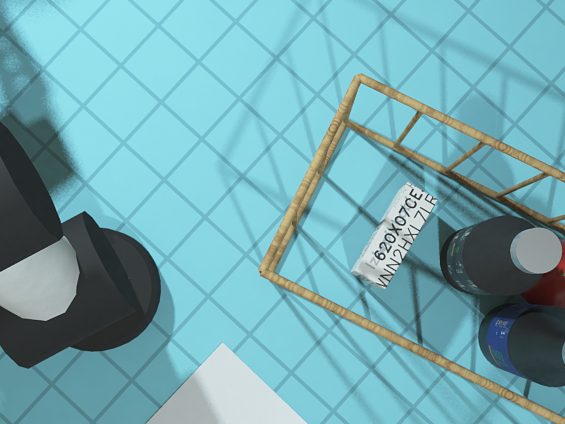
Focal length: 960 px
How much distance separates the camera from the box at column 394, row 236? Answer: 0.79 m
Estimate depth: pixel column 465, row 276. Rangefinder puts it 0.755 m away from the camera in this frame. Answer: 0.755 m
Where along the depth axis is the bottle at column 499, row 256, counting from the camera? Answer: 0.679 m
